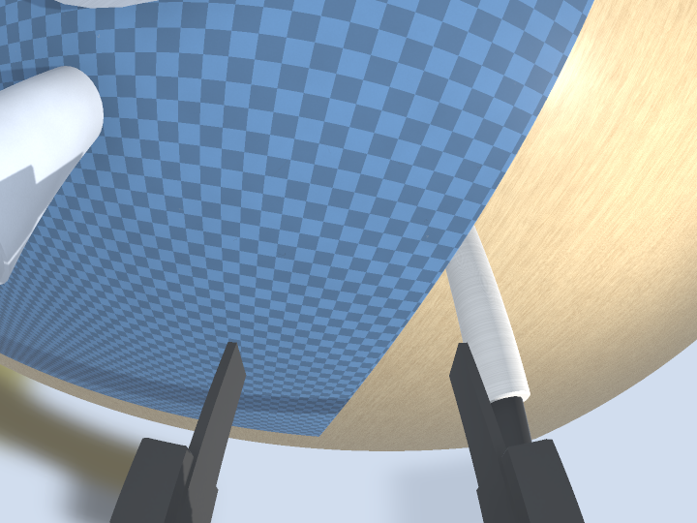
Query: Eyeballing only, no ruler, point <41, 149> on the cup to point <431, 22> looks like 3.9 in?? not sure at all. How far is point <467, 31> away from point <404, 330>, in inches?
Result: 61.8
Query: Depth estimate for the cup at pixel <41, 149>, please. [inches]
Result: 3.8
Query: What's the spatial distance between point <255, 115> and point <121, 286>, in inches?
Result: 8.7
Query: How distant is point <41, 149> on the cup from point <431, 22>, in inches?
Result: 7.3
